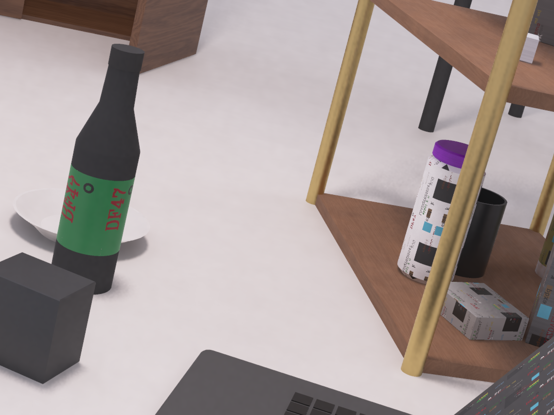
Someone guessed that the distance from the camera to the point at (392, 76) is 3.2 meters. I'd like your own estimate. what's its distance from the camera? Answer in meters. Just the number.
2.503
